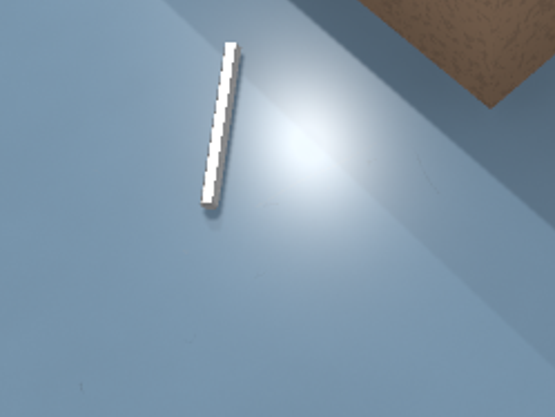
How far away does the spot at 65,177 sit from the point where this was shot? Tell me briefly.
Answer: The camera is separated from the spot at 65,177 by 0.236 m.
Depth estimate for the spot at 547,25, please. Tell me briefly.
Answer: The spot at 547,25 sits 0.207 m from the camera.
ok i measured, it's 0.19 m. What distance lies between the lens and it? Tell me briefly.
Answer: The depth of the spot at 547,25 is 0.19 m.
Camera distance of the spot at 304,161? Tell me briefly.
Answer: The spot at 304,161 has a depth from the camera of 0.205 m.
